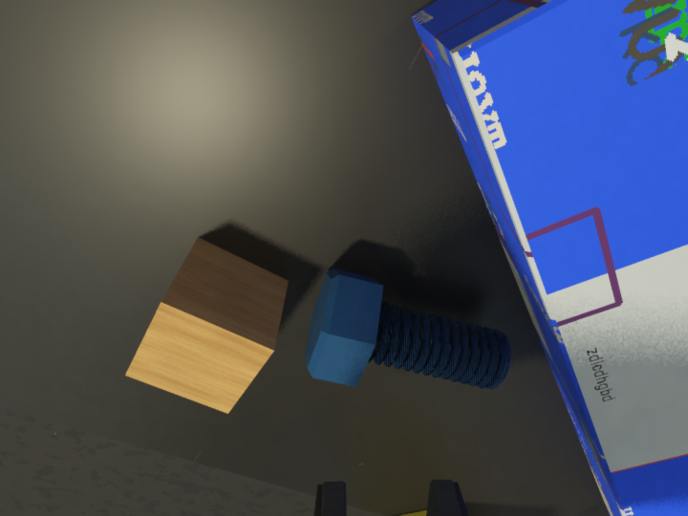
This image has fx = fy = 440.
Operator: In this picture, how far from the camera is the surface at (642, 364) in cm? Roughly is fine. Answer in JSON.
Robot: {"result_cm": 9}
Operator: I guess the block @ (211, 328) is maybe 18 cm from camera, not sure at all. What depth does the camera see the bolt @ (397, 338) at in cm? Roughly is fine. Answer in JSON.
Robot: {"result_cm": 13}
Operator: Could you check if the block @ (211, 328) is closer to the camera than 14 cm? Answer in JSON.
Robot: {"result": true}
